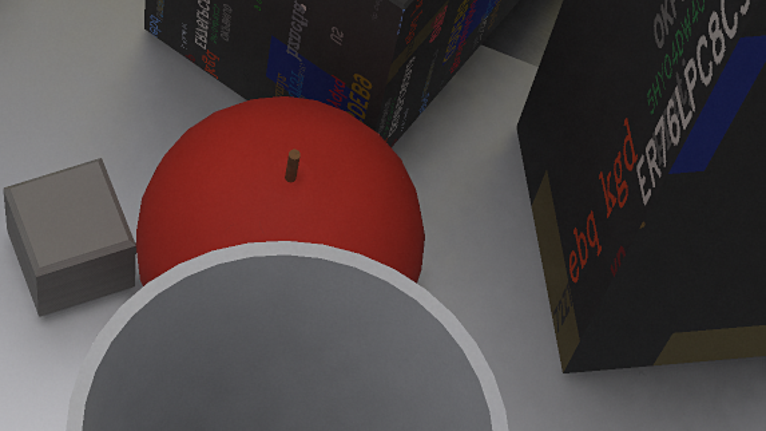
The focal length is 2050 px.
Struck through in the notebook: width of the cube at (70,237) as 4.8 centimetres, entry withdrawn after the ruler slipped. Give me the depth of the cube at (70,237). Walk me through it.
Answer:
Physical span ≈ 2.8 cm
Edges: (16, 254), (124, 219)
Span in pixels = √((124 - 16)² + (254 - 219)²) = 114 px
Depth = focal length × physical span / span in pixels = 2050 × 2.8 / 114 = 50.4 cm
